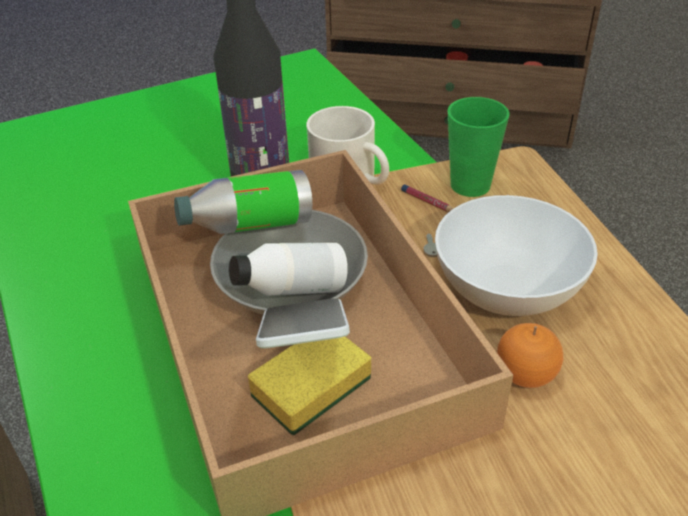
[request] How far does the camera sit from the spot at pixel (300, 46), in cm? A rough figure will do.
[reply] 312 centimetres
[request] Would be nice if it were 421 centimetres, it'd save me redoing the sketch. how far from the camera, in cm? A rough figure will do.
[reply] 312 centimetres
